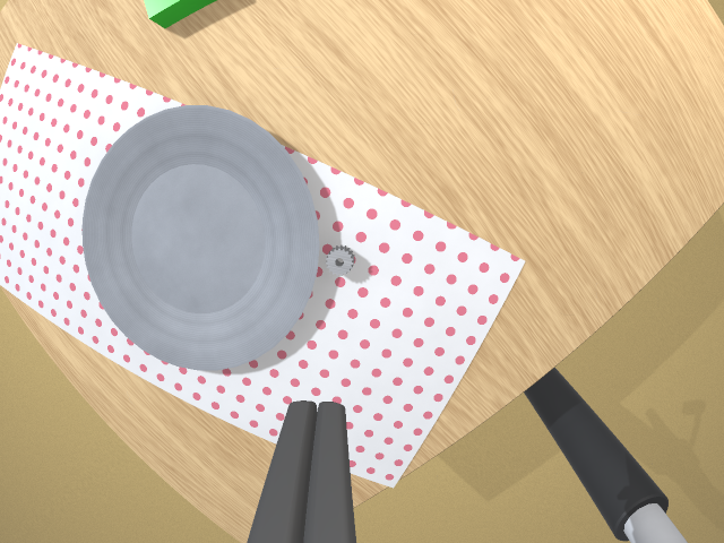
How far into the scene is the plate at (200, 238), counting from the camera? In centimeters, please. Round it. Approximately 37 centimeters.
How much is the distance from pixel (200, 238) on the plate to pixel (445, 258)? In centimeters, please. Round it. Approximately 22 centimeters.
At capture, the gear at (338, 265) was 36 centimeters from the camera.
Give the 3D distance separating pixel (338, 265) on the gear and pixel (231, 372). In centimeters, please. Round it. Approximately 16 centimeters.
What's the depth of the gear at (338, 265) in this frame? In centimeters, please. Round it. 36 centimeters.
